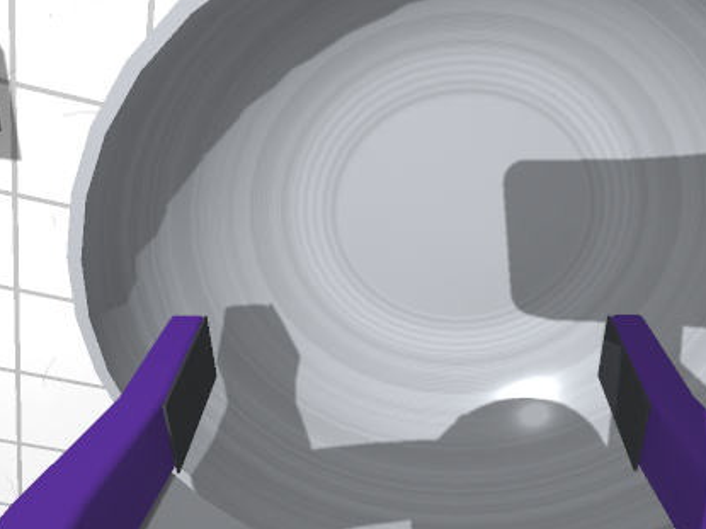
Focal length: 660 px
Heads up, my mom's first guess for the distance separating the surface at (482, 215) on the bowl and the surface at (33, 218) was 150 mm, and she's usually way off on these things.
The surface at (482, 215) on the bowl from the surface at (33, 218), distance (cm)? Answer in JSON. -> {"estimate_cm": 13.6}
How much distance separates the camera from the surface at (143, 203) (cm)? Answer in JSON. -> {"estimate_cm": 16.2}
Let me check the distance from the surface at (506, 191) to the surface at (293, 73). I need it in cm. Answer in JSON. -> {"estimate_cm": 7}
